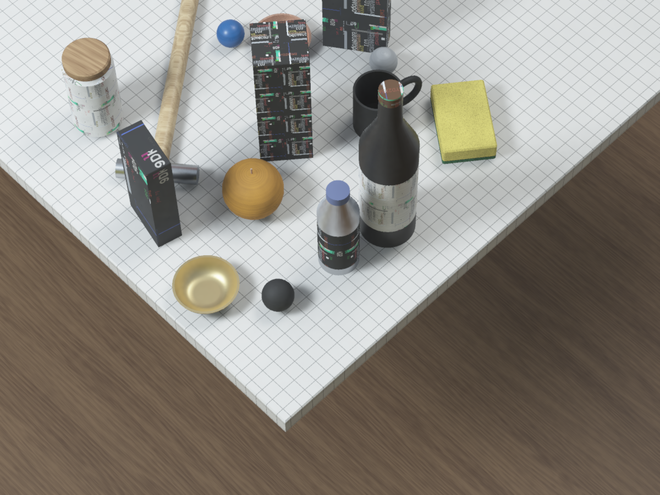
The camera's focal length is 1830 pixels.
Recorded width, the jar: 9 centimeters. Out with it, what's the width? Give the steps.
Physical size ≈ 9.0 cm (from the question)
Answer: 9.0 cm
